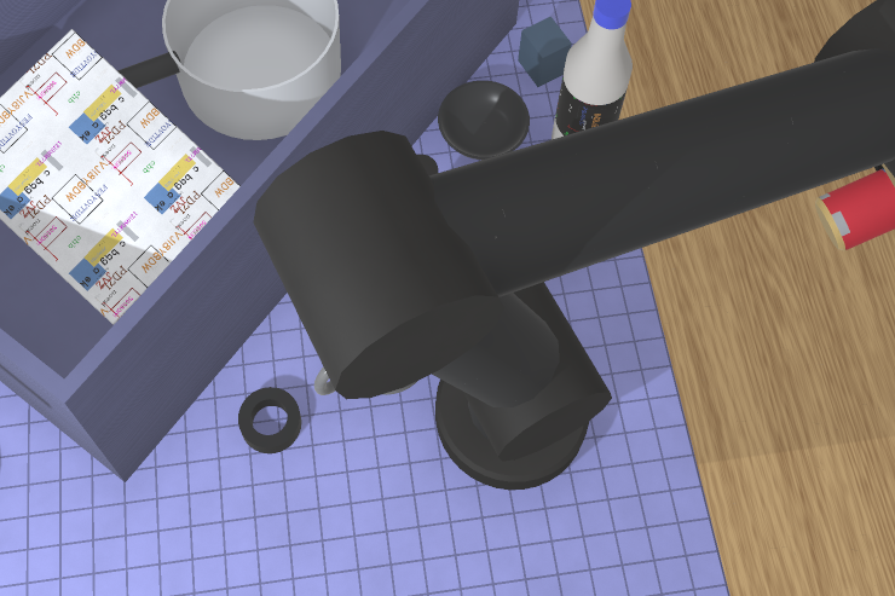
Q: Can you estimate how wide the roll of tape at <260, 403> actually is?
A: 5.4 centimetres
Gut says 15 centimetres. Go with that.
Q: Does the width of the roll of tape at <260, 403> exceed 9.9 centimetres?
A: no
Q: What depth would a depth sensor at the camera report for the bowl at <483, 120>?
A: 127.1 centimetres
